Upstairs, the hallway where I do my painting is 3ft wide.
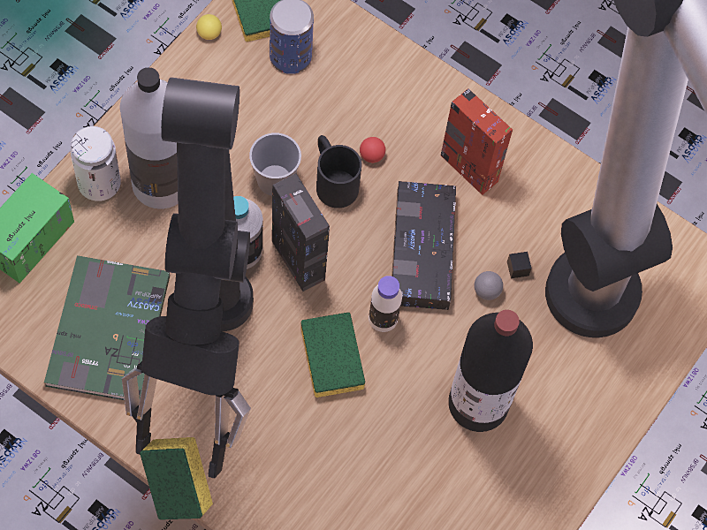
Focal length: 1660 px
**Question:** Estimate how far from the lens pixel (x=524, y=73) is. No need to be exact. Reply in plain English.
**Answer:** Its depth is about 12ft.

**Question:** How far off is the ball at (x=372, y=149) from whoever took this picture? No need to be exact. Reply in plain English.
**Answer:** Around 8ft.

